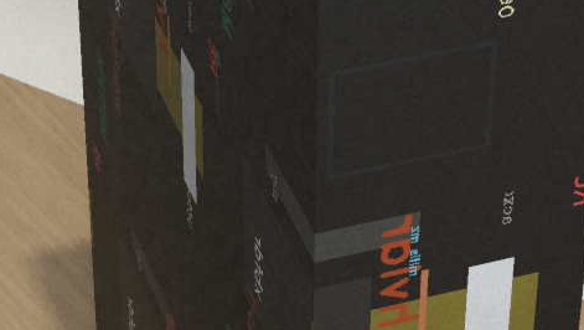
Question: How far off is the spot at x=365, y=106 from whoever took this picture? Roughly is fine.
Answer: 46 cm

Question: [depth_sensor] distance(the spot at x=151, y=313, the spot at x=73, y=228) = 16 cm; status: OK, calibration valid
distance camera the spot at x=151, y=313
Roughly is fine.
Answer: 66 cm

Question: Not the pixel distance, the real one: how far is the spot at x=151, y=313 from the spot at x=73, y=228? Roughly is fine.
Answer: 16 cm

